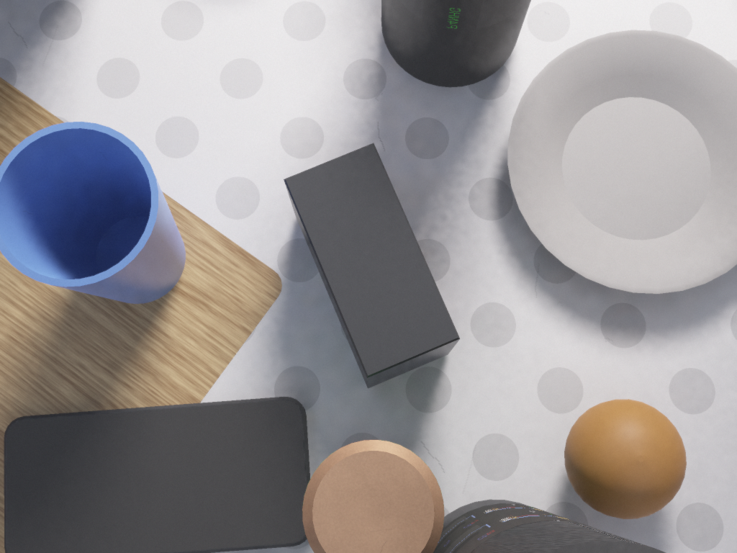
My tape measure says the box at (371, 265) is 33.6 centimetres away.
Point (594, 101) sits 40.1 centimetres from the camera.
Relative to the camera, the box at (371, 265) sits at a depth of 33.6 centimetres.
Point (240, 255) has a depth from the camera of 39.3 centimetres.
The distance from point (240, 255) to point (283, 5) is 11.3 centimetres.
